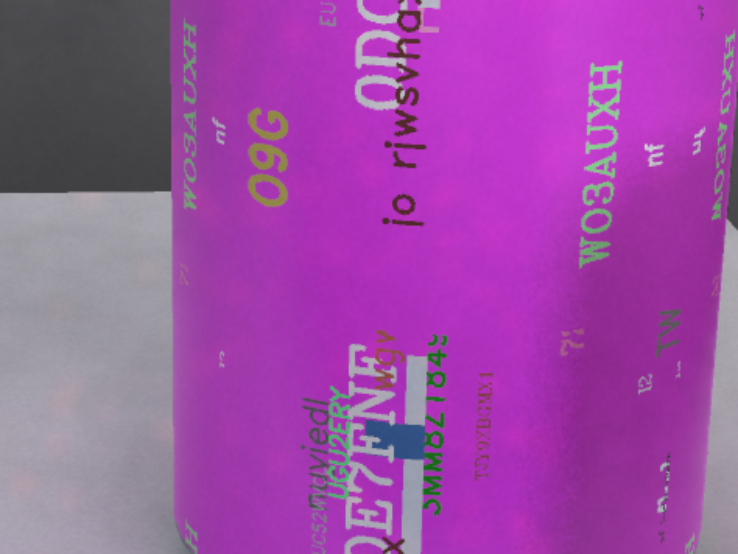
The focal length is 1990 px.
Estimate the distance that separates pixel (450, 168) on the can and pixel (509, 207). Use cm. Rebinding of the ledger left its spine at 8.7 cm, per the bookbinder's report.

approx. 0.8 cm

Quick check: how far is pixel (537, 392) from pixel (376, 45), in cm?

approx. 4.7 cm

